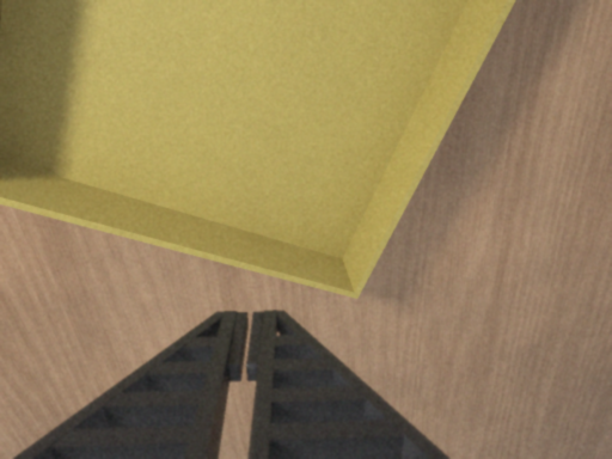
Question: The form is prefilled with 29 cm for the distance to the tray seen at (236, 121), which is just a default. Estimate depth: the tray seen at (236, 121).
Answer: It's roughly 21.7 cm from the lens.

